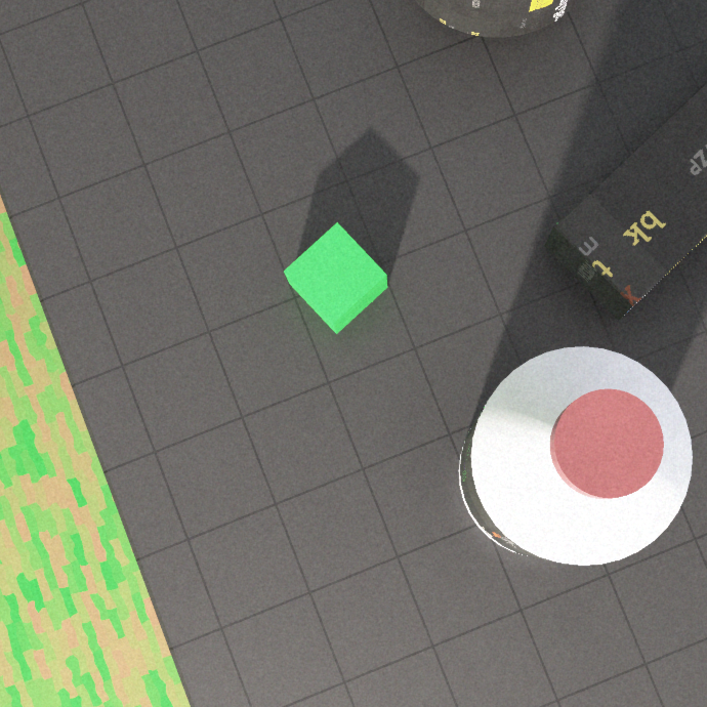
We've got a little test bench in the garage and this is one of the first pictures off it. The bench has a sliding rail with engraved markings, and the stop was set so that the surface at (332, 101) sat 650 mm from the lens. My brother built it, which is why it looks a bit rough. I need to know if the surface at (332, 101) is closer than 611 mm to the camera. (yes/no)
no
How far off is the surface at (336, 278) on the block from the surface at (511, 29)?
approx. 142 mm
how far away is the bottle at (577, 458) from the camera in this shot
approx. 420 mm
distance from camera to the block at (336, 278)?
approx. 607 mm
